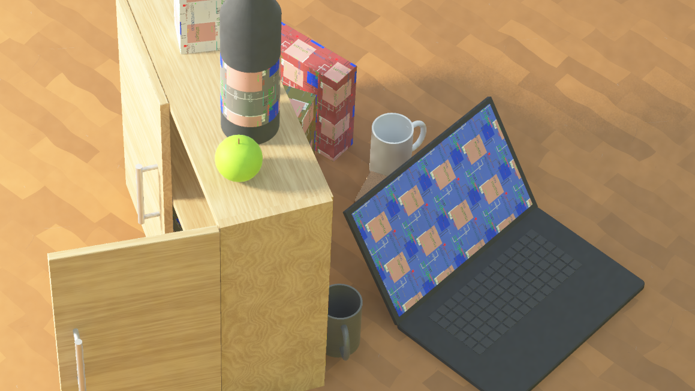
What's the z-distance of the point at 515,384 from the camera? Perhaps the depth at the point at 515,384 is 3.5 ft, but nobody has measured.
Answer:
around 12.3 ft
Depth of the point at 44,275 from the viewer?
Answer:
around 12.8 ft
